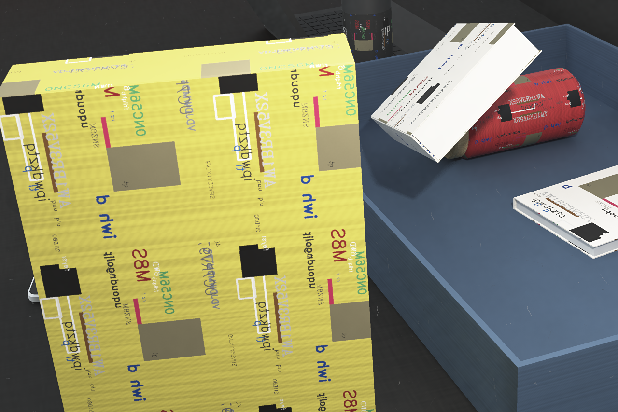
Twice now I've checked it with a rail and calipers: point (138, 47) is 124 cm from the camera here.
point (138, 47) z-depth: 124 cm
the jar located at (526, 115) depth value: 86 cm
